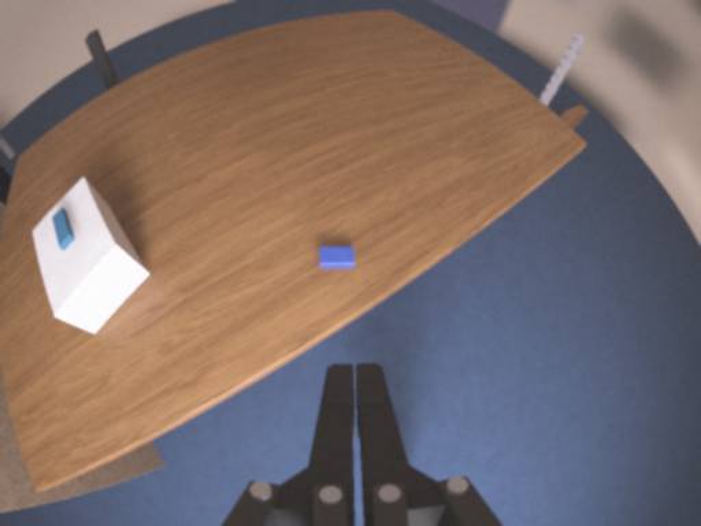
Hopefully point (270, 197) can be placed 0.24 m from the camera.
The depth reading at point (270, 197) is 0.4 m.
